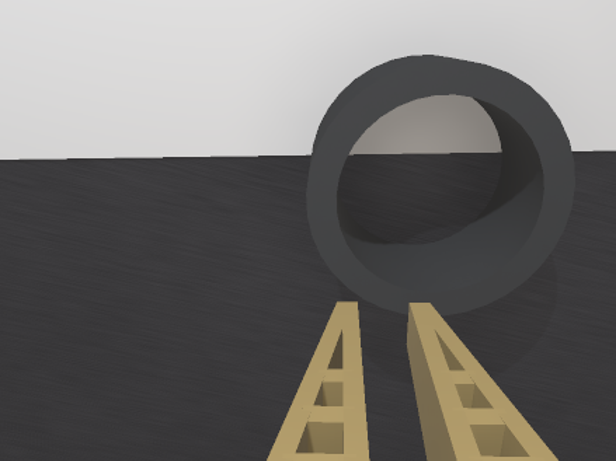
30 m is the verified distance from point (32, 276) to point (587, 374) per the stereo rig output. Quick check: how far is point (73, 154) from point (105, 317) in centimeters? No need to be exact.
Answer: Roughly 9 cm in a straight line.
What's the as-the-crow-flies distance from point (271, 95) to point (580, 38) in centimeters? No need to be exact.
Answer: Approximately 13 cm.
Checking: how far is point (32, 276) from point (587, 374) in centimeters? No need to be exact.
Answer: It looks closer to 30 cm, so I'd double-check that 30 m.
